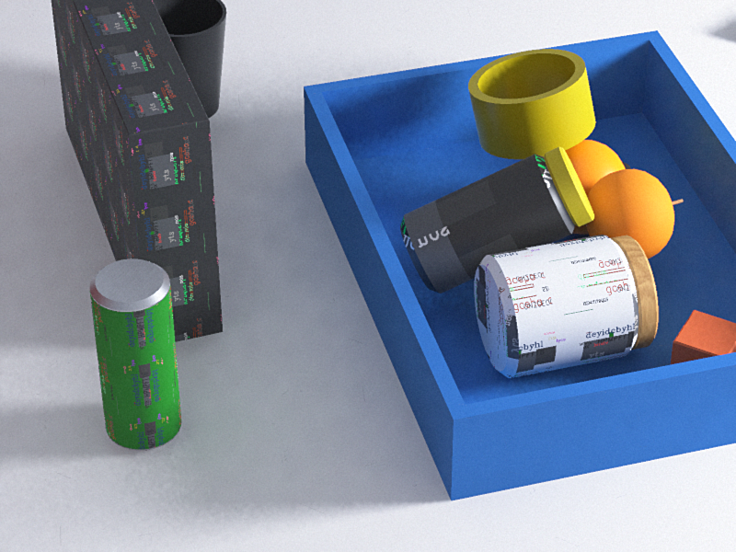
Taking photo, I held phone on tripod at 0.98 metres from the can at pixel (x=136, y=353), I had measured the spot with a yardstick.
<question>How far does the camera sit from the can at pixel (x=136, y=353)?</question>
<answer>0.98 metres</answer>
